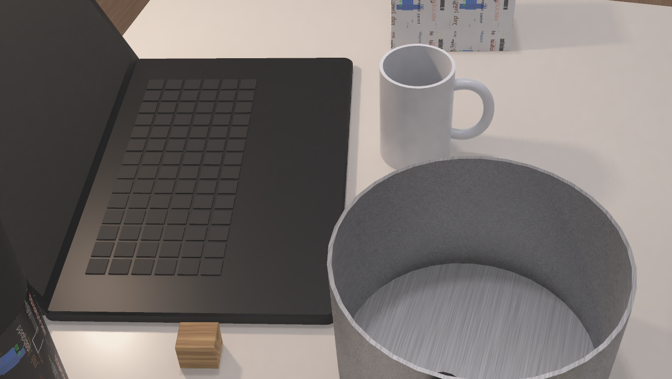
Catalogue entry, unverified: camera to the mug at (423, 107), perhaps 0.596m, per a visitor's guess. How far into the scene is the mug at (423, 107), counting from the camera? 0.766m
